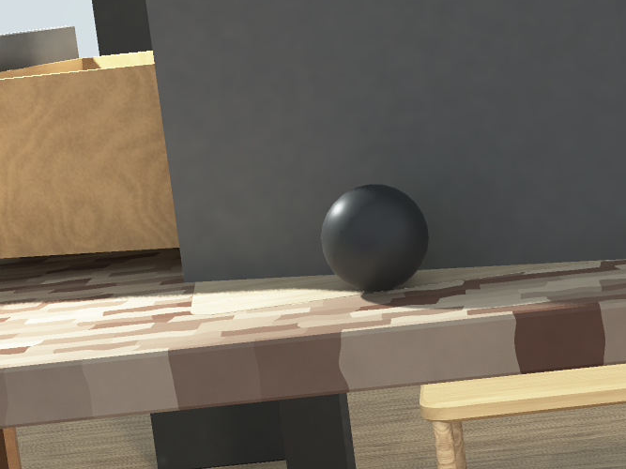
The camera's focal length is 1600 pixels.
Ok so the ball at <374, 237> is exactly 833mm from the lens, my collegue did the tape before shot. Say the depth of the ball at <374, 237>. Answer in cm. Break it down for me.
Depth = 83.3 cm (from the question)
So the depth is 83.3 cm.
